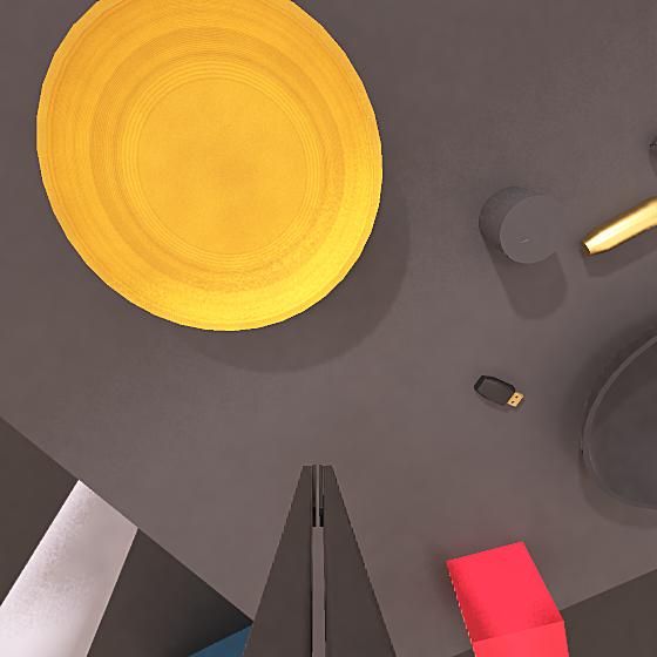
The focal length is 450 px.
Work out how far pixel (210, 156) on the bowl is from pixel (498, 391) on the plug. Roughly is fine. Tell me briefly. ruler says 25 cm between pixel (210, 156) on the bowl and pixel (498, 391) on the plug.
From what you told me, 25 cm.
